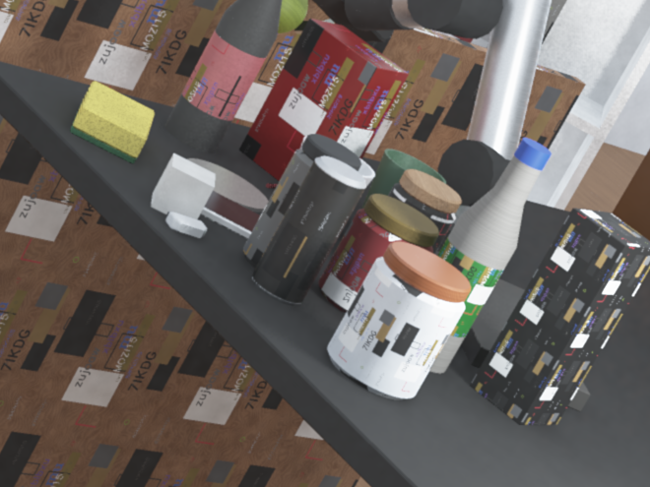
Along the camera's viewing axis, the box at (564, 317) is 2.51m out.
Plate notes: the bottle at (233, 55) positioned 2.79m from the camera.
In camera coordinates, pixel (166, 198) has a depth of 2.57m.
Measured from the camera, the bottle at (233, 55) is 2.79m away.
